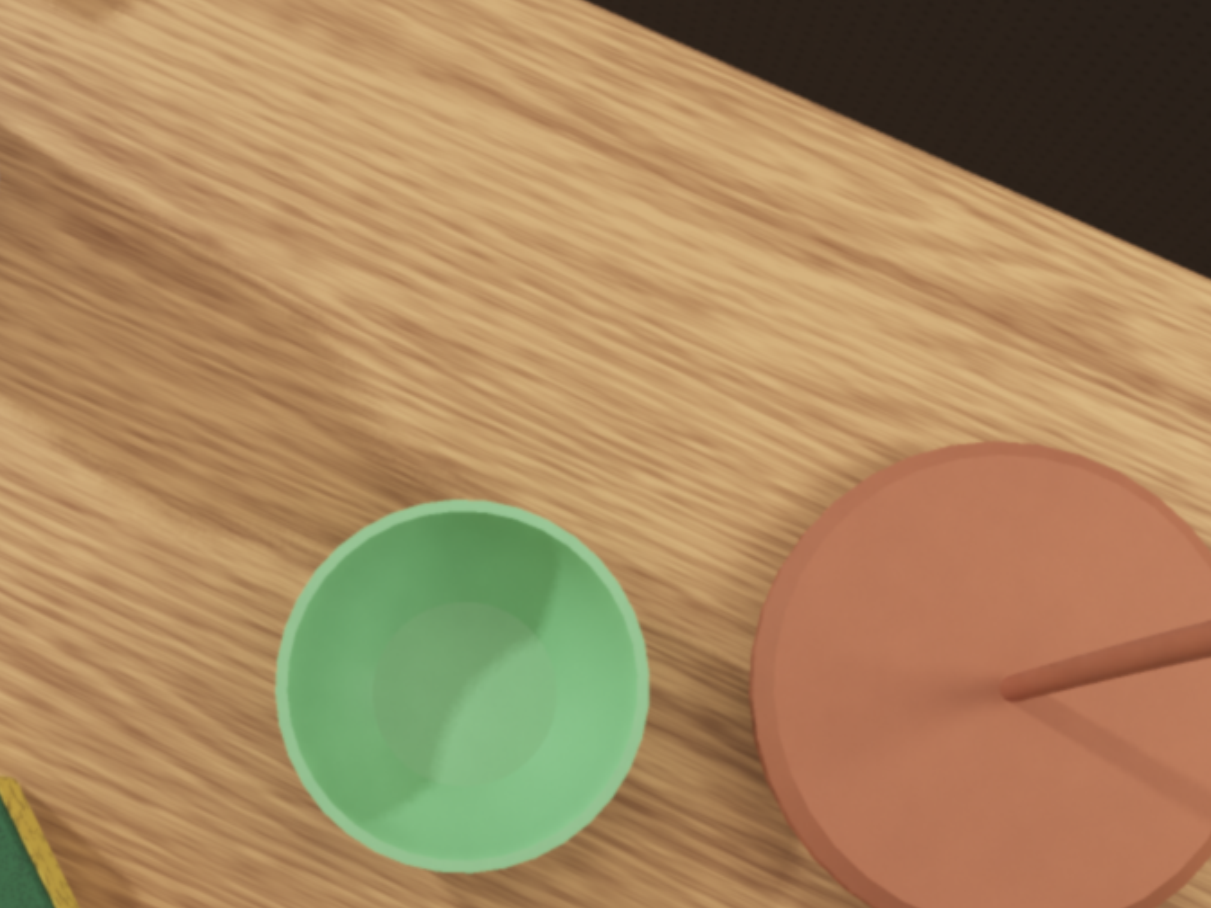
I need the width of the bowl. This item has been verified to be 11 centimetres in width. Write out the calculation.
Physical span ≈ 11.0 cm (your figure)
So the width is 11.0 cm.
